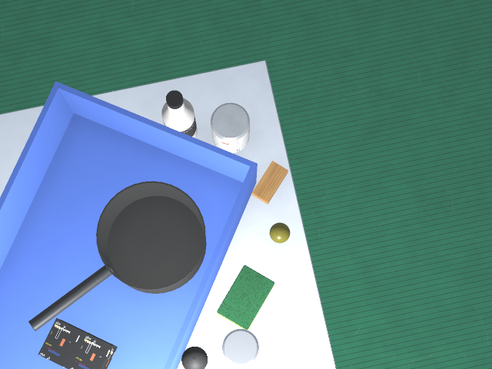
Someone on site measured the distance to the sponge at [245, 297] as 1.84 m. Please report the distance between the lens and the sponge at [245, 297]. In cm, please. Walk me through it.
Depth = 184.0 cm (your figure)
No estimate is needed, so the answer is 184.0 cm.
